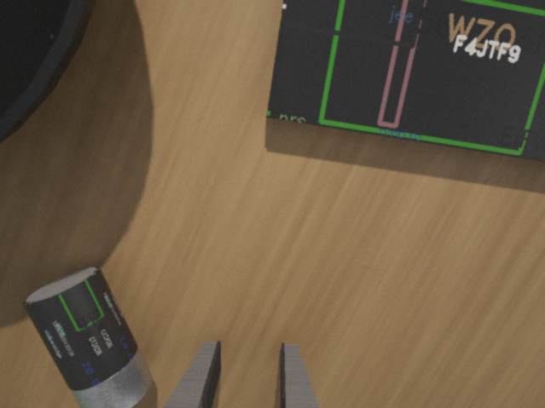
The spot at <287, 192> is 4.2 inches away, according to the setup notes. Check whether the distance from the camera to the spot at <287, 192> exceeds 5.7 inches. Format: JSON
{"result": false}
